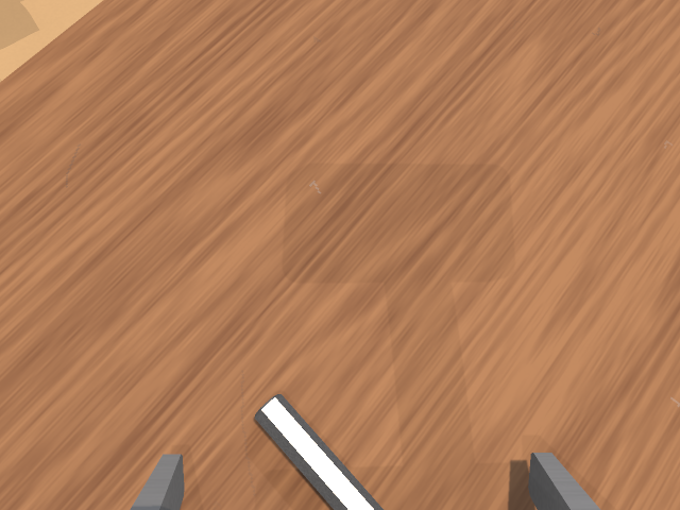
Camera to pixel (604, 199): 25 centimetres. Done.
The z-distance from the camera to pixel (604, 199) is 25 centimetres.
